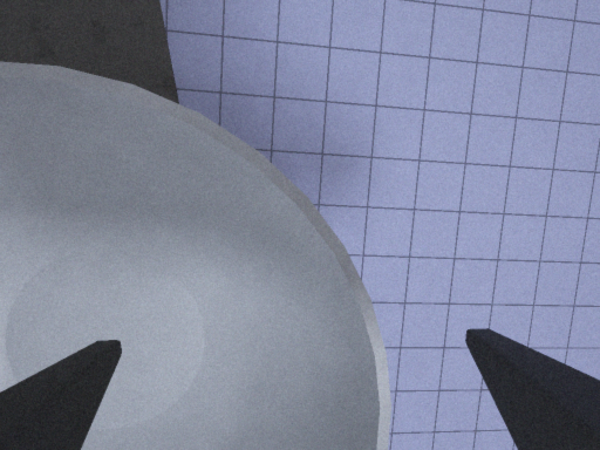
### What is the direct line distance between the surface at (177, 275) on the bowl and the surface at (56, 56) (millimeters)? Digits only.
83

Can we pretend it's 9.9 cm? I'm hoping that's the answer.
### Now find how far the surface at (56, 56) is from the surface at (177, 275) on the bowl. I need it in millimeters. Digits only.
83

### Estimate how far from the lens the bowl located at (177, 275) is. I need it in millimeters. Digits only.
159

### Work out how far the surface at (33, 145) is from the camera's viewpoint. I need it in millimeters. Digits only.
122

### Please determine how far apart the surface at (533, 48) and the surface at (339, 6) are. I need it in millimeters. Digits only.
78

